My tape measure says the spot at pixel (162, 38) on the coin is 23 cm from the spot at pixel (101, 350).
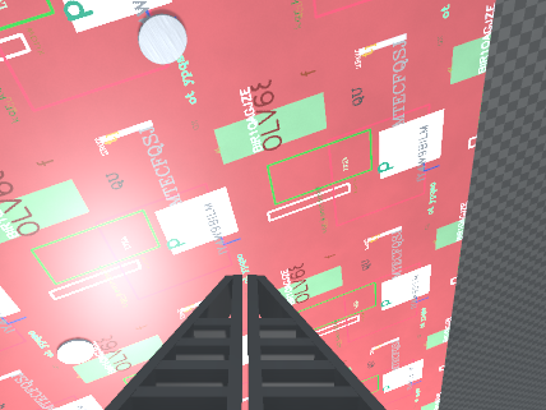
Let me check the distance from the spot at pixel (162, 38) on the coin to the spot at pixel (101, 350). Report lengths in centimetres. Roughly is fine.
23

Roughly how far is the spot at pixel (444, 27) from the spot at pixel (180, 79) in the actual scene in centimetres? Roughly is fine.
15

